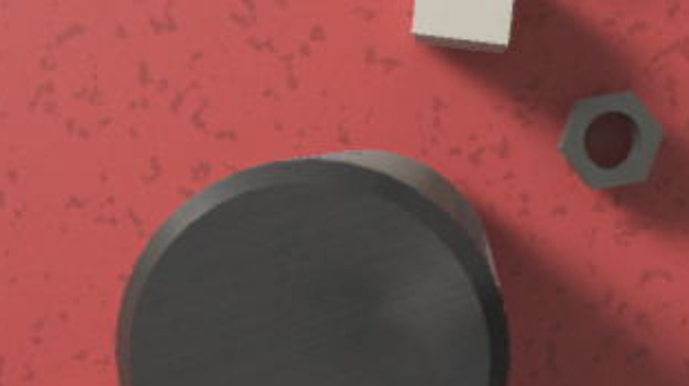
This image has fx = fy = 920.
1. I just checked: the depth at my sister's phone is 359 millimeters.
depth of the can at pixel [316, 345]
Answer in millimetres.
169 millimeters
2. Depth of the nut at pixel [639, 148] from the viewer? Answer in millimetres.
254 millimeters
